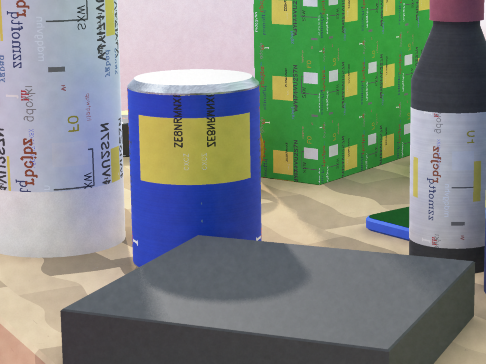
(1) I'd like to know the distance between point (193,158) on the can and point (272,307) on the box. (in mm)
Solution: roughly 149 mm
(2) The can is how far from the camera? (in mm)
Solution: Somewhere near 717 mm.
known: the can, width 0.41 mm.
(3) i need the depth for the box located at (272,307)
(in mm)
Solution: It's about 591 mm away.
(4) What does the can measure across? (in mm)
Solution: Roughly 73 mm. The 0.41 mm figure must have the wrong number or unit.
